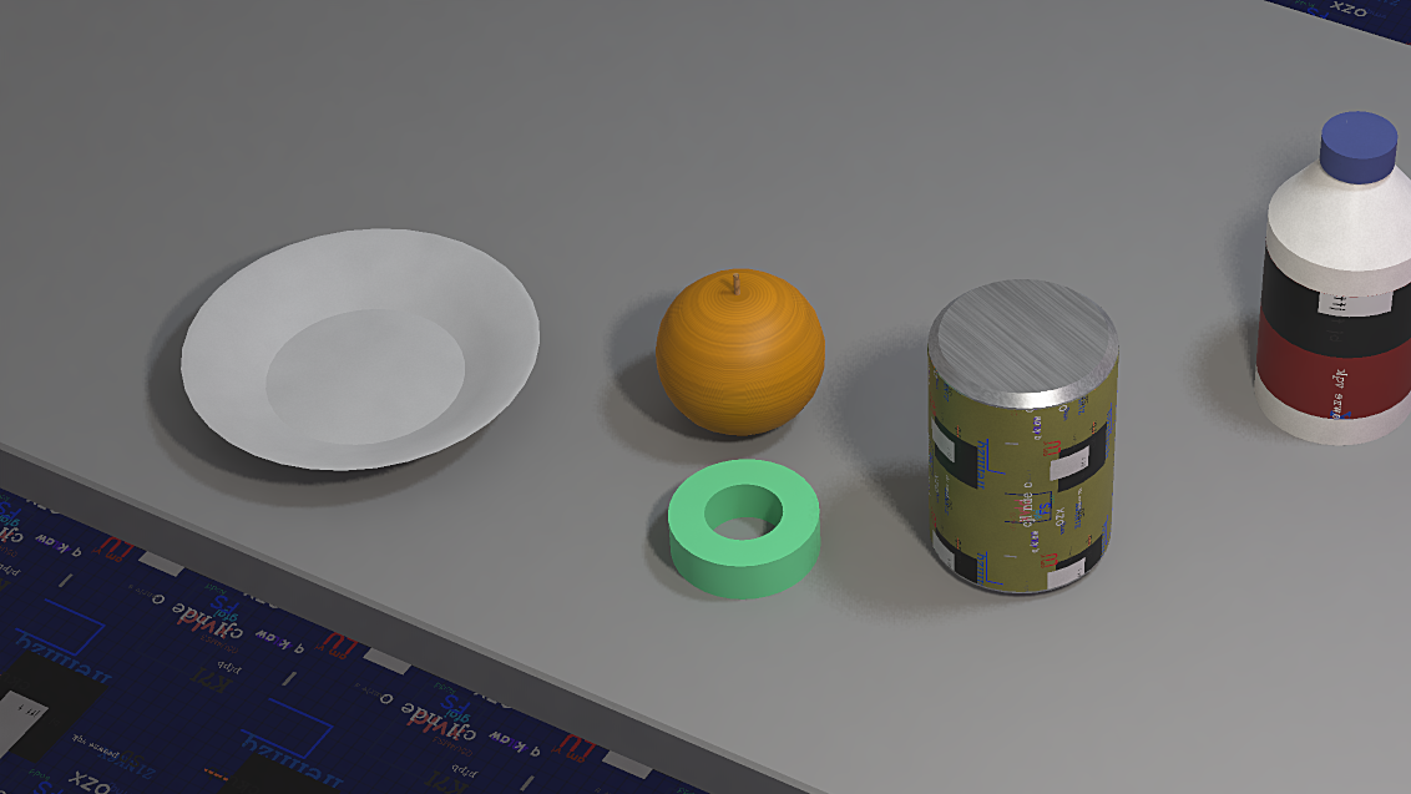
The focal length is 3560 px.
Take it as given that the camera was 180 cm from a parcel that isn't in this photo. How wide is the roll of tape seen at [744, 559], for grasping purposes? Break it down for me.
Depth ≈ 143.4 cm
Edge pixels: (669, 529), (819, 529)
Span in the image = 819 - 669 = 150 px
Real span = depth · span in the image / focal length = 143.4 · 150 / 3560 = 6.0 cm
